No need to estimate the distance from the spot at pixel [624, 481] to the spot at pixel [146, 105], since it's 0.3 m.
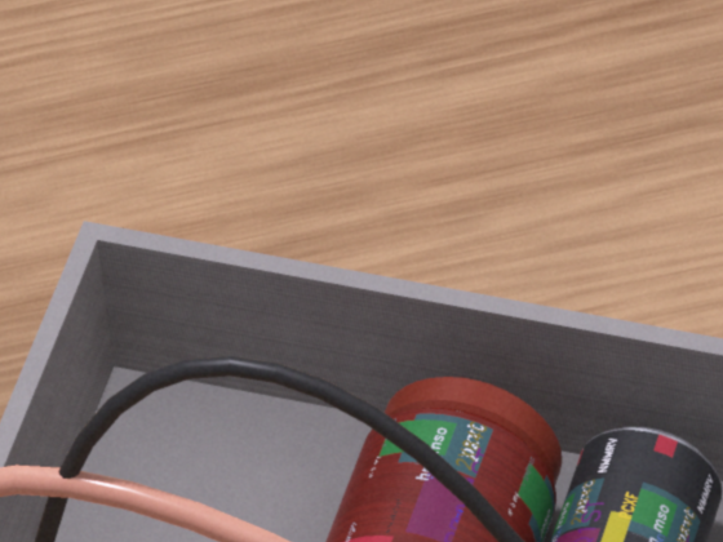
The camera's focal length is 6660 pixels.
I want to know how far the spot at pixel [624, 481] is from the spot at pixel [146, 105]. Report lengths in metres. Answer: No need to estimate: it's 0.3 m.
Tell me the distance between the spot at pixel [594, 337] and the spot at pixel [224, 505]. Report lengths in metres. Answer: It comes to 0.15 m.
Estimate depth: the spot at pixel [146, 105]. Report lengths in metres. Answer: 2.53 m.
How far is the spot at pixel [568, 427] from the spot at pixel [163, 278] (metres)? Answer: It comes to 0.16 m.
